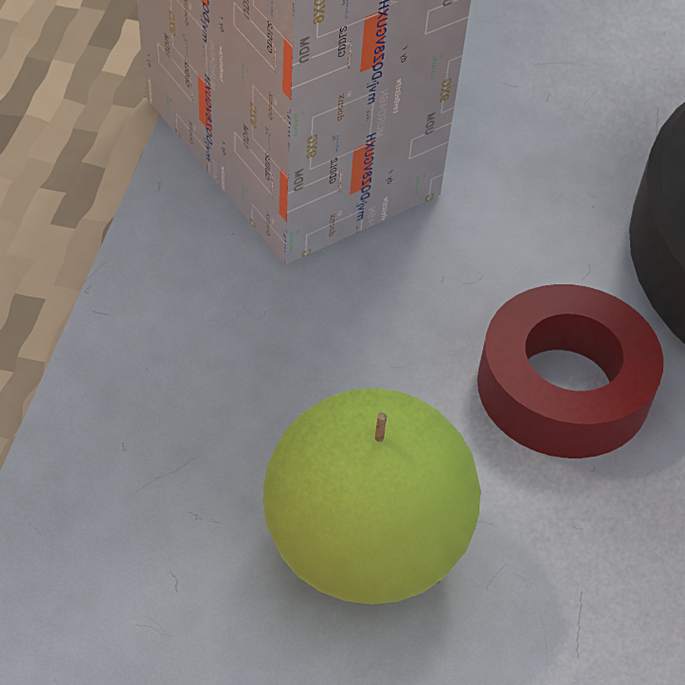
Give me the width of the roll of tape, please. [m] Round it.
0.06

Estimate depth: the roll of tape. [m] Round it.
0.48

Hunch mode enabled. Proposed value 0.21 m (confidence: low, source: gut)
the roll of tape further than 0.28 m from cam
yep

